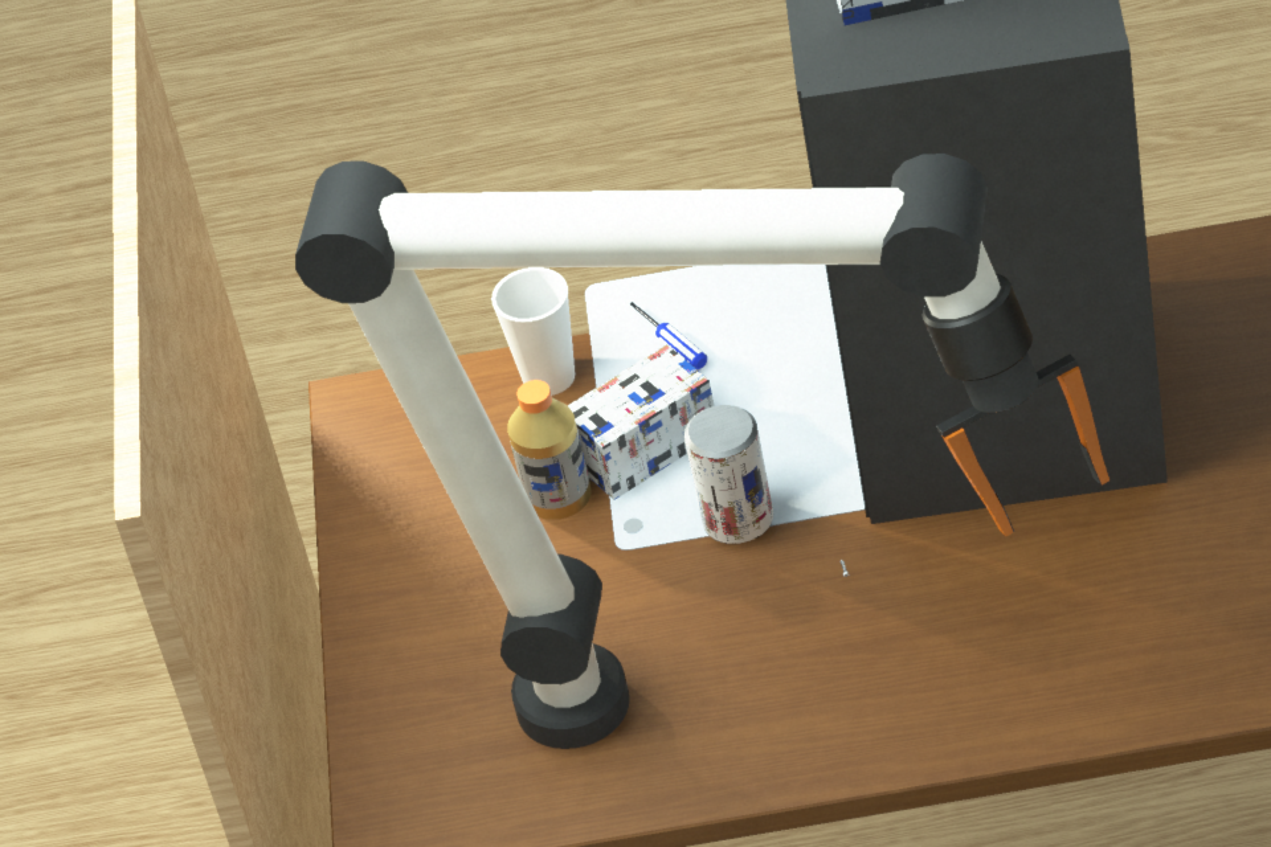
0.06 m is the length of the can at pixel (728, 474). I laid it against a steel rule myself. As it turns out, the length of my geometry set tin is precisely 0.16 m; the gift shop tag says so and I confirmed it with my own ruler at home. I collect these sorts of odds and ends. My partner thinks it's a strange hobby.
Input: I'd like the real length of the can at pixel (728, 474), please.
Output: 0.06 m
